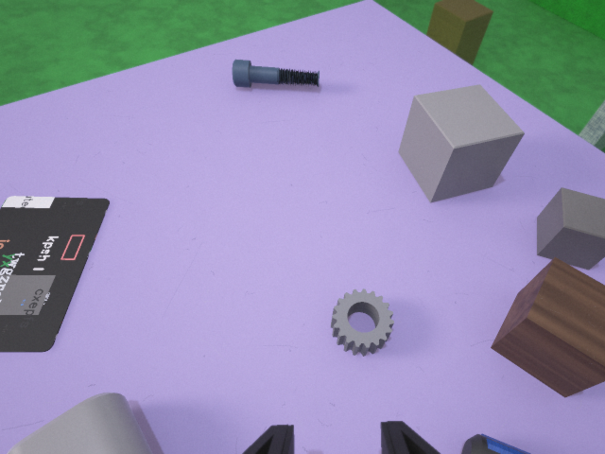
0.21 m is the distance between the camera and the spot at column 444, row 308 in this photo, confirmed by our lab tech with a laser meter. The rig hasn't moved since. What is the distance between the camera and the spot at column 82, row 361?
0.196 m

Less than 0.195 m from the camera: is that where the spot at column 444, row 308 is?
nope

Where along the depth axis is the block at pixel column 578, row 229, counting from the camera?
0.203 m

